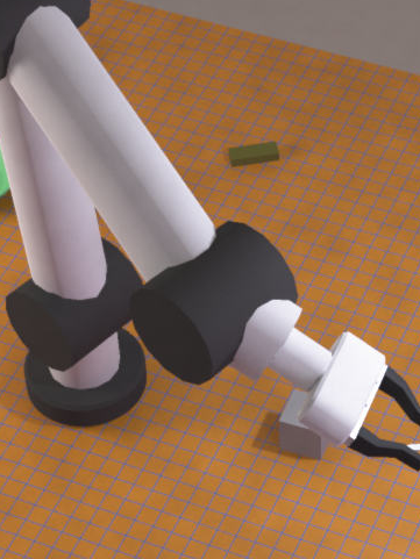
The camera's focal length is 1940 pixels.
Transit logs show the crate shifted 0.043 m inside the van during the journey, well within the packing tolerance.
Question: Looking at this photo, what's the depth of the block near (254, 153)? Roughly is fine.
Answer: Approx. 2.5 m

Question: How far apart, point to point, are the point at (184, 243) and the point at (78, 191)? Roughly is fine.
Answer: Approx. 0.3 m

